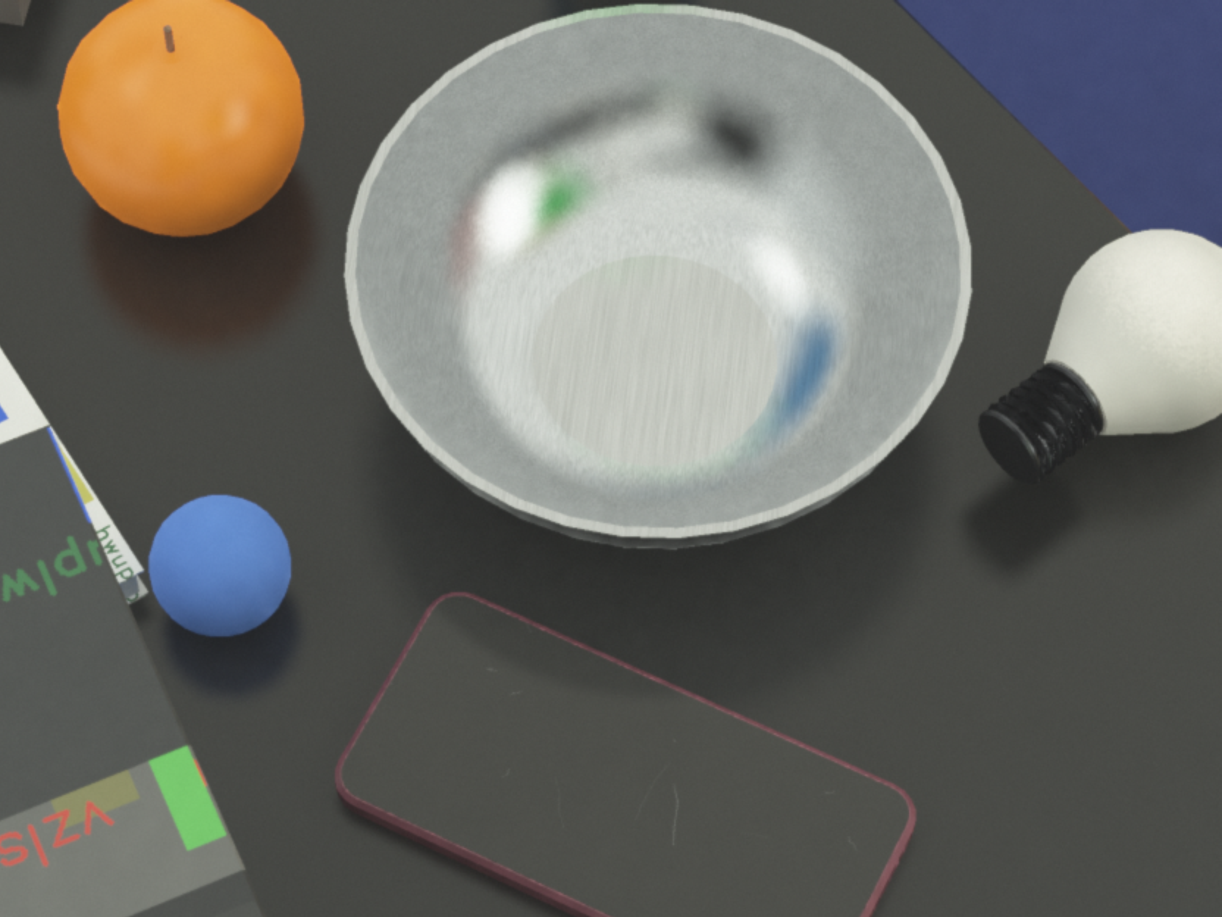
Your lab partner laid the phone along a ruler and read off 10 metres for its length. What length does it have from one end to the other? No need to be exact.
Roughly 0.15 metres. The 10 metres figure must have the wrong number or unit.

